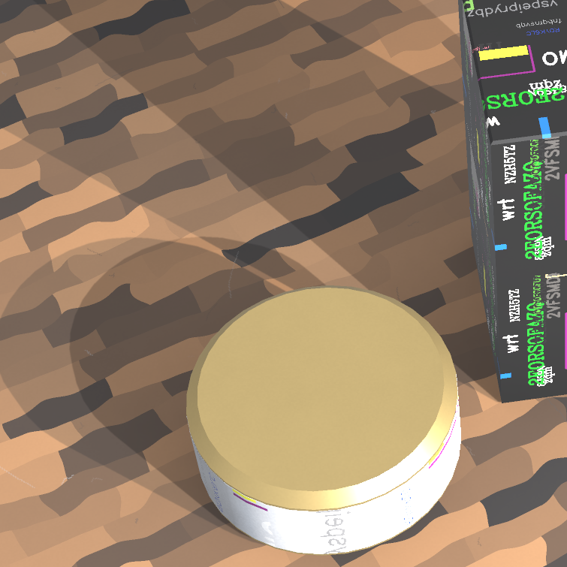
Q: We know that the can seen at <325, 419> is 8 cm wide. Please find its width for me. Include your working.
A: Actual span: about 8.0 cm (as stated)
So the width is 8.0 cm.
